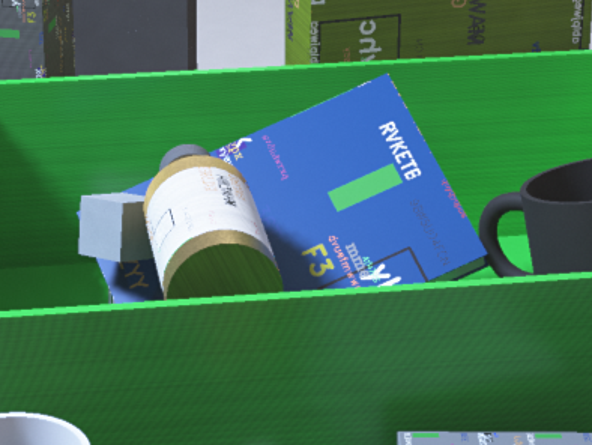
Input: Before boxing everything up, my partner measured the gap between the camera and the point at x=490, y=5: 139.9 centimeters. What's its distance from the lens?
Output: 139.9 centimeters
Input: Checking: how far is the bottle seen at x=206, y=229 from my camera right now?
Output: 102.9 centimeters
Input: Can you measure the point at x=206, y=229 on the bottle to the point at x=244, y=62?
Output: 323.8 centimeters
